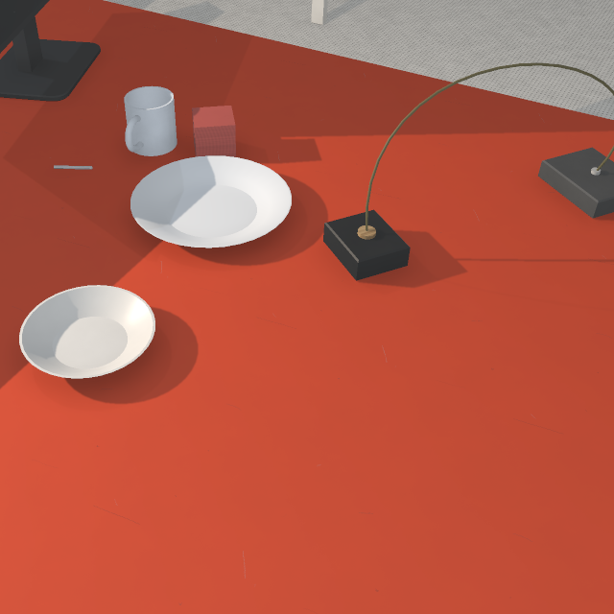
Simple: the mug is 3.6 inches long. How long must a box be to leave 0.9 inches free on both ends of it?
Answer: 5.4 inches
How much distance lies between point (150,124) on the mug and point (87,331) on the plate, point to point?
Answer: 13.1 inches
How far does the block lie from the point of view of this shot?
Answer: 39.5 inches
